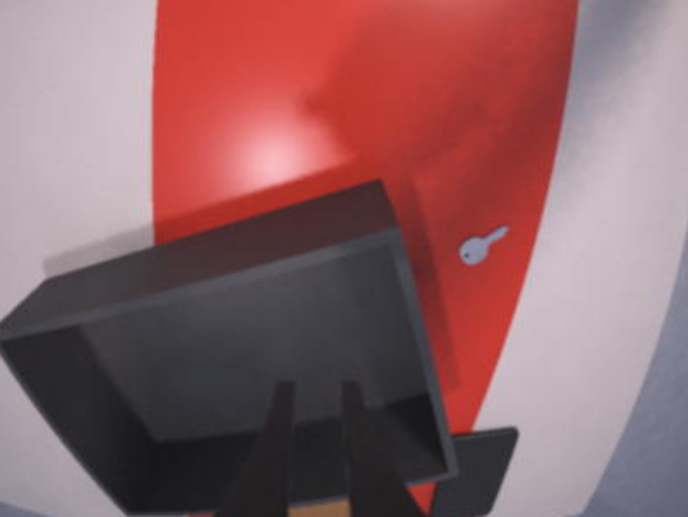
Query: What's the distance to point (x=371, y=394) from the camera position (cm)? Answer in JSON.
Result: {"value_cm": 38.7}
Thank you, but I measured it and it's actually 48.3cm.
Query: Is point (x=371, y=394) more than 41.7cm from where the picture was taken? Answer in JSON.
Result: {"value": true}
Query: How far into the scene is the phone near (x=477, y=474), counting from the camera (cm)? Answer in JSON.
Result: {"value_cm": 54.8}
